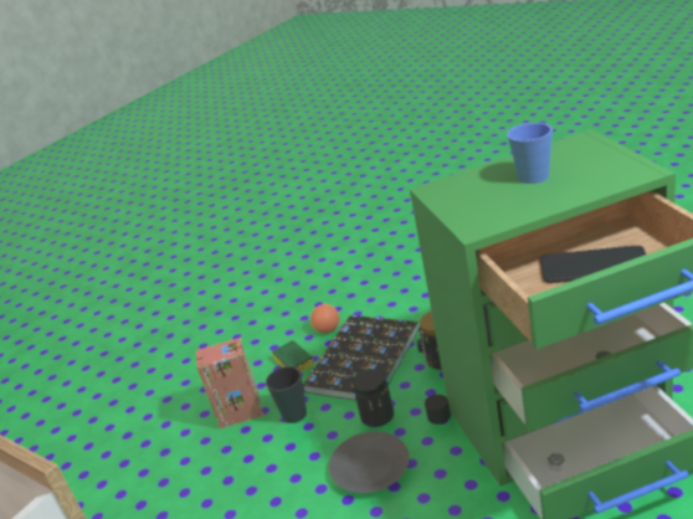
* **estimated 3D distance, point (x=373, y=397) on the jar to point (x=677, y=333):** 549 mm
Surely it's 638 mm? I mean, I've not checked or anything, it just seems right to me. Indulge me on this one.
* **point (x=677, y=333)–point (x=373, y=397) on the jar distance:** 549 mm
